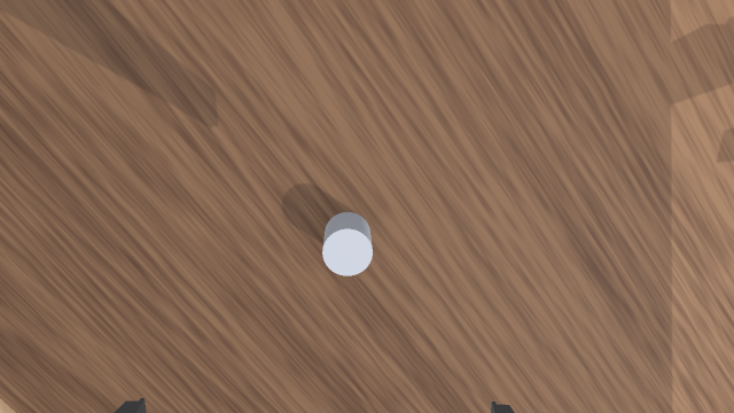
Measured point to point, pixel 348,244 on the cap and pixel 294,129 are 4.9 cm apart.
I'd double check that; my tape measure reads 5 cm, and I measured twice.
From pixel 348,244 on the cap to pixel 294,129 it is 5 cm.
